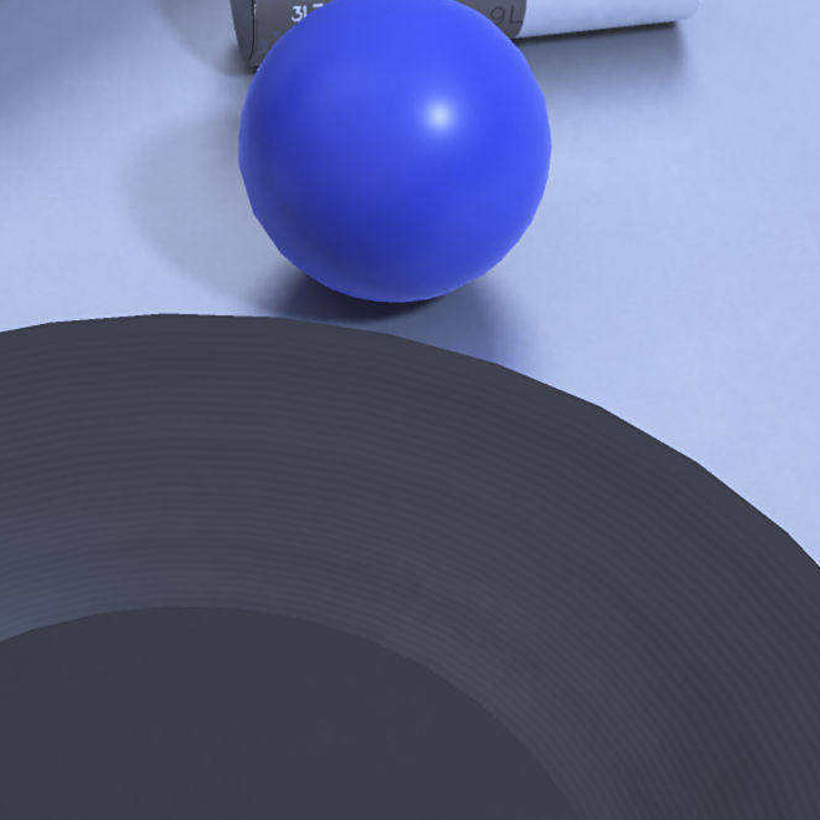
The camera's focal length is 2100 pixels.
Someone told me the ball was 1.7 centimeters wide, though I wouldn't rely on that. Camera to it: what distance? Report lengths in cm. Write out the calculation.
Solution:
True size ≈ 3.8 cm
Opposite edges: (255, 214), (532, 75)
Apparent size = √((532 − 255)² + (214 − 75)²) = 310 px
Distance = focal length × true size / apparent size = 2100 × 3.8 / 310 = 25.7 cm
